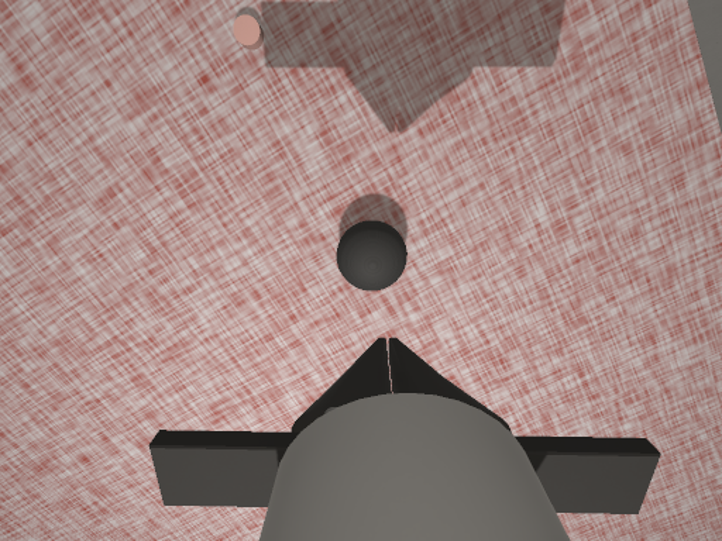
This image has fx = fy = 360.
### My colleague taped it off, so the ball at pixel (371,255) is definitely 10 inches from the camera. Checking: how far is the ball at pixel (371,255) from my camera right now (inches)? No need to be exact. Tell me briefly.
No need to estimate: it's 10 inches.

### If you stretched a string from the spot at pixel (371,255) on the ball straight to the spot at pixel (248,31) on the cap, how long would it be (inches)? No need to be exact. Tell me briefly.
Straight line: 7 inches.

